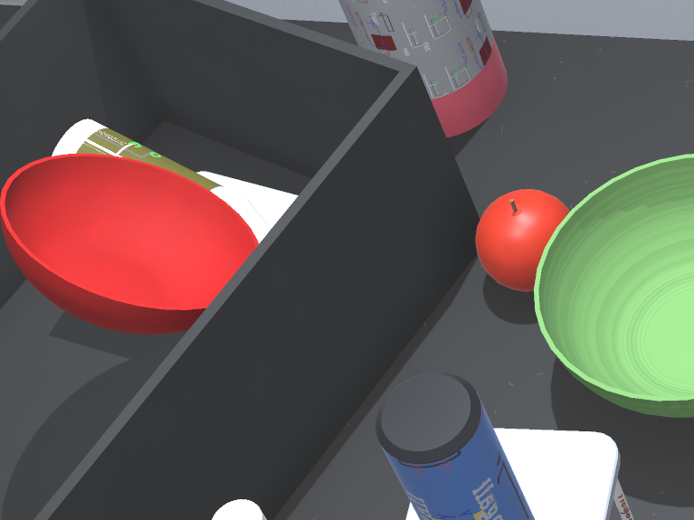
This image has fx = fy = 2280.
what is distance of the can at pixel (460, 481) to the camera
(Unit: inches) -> 43.3
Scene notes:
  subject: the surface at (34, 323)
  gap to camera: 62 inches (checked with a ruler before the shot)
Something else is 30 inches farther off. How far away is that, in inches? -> 92
